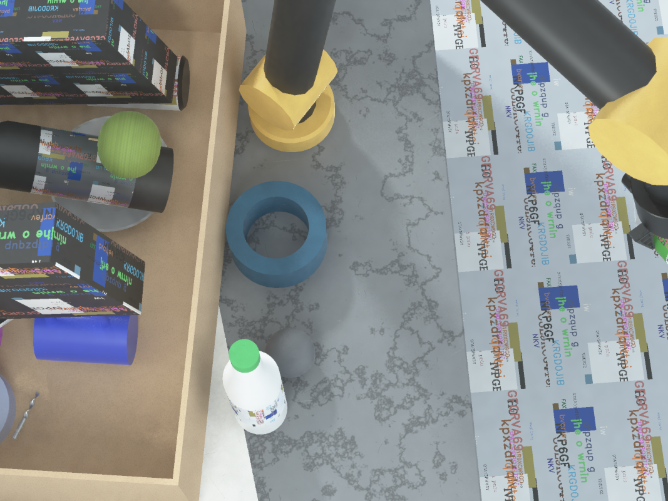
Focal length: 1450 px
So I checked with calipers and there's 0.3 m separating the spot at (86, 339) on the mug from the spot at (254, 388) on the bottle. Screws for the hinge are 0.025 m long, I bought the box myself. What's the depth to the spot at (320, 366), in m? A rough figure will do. 2.1 m.
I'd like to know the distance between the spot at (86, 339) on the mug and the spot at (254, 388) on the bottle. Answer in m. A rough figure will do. The stated value is 0.3 m.
